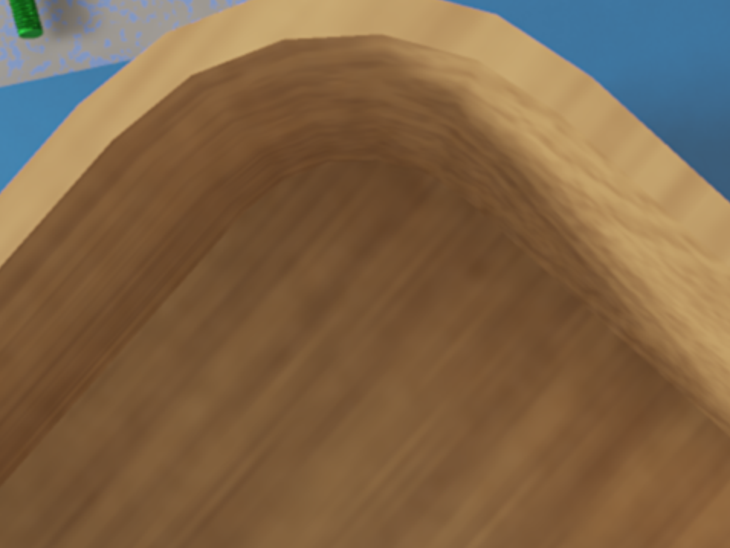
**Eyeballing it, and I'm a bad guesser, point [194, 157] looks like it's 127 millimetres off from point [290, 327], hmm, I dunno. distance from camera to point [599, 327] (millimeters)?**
158

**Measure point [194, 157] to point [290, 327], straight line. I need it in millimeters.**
61

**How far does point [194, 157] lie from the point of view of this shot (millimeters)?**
103

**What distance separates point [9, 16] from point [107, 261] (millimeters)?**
86

